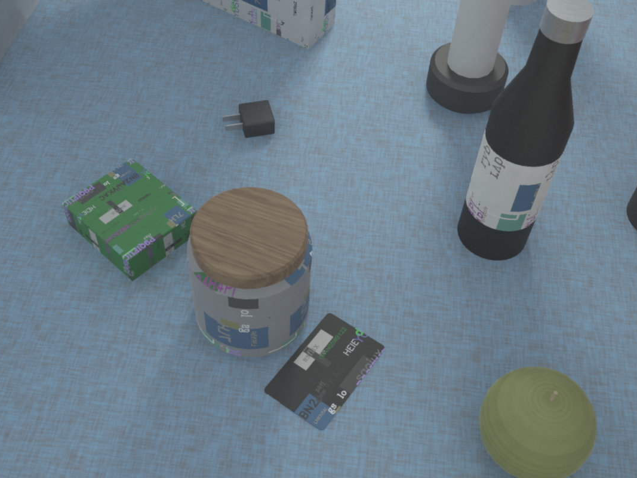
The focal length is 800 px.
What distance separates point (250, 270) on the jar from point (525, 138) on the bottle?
0.215 metres.
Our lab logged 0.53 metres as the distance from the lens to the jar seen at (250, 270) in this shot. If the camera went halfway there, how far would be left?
0.265 metres.
